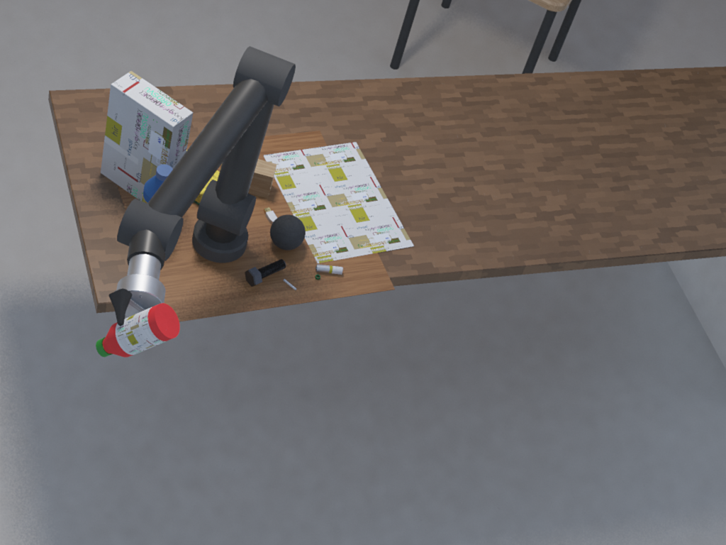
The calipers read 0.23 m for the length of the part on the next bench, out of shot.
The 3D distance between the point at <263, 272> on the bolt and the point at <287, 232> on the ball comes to 0.09 m.
